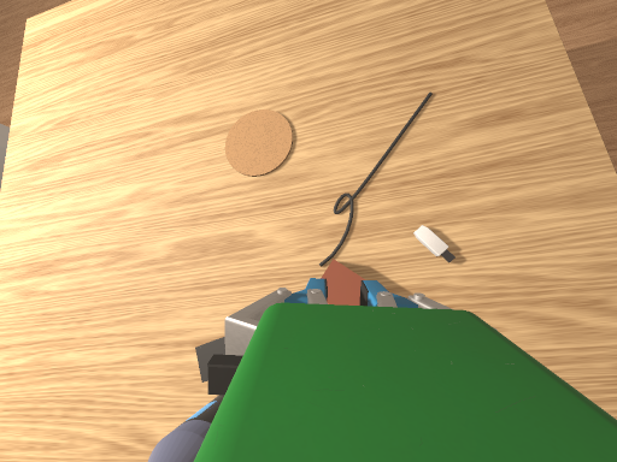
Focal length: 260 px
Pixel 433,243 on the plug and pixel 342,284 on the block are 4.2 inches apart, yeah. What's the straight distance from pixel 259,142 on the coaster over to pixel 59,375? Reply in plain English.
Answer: Taking depth into account, pixel 259,142 on the coaster and pixel 59,375 are 16.9 inches apart.
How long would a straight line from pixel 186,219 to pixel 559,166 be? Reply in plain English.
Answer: In the real scene, pixel 186,219 and pixel 559,166 are separated by 17.8 inches, point to point.
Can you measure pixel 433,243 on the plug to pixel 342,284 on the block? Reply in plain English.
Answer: The Euclidean distance from pixel 433,243 on the plug to pixel 342,284 on the block measures 4.2 inches.
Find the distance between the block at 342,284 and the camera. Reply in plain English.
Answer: The camera sees the block at 342,284 at a depth of 10.8 inches.
